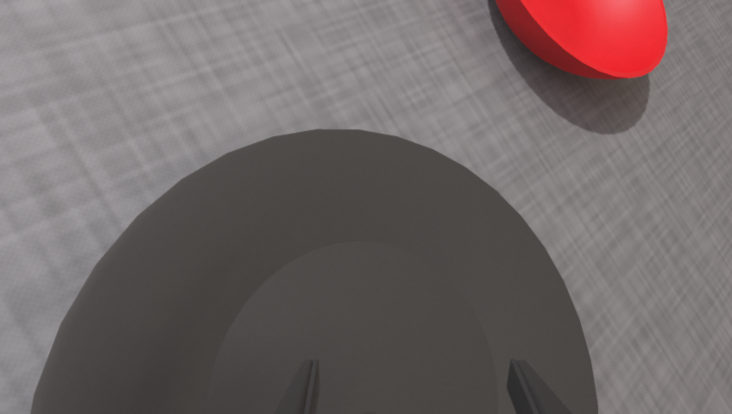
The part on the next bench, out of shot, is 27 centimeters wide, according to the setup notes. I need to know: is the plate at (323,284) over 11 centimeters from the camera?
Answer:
Yes.
